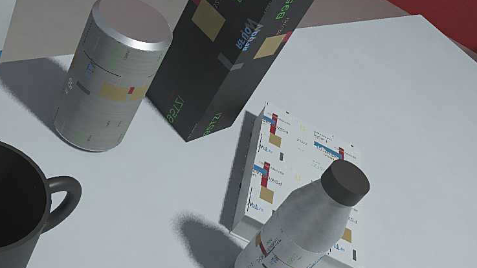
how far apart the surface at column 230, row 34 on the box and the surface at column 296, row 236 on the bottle 18.5 cm.
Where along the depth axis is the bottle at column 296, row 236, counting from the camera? 39.8 cm.
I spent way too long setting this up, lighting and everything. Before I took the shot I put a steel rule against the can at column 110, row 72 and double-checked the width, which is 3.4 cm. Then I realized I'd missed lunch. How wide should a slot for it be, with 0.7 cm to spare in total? 4.1 cm.
